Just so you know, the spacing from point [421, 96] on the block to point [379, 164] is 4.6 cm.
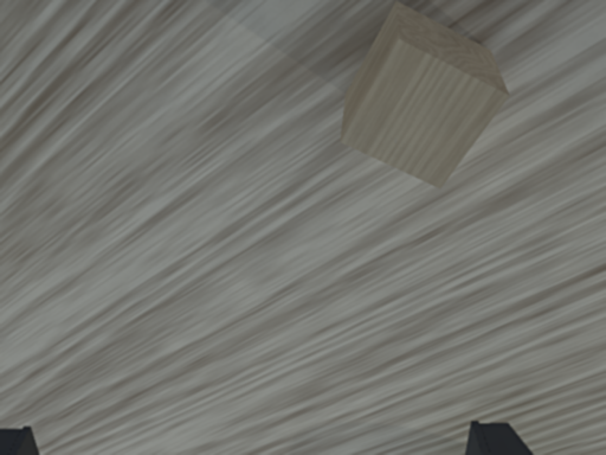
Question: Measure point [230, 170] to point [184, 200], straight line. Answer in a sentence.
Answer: The direct distance between point [230, 170] and point [184, 200] works out to 2.1 cm.

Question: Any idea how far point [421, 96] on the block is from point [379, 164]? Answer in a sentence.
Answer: The segment joining point [421, 96] on the block and point [379, 164] has a length of 4.6 cm.

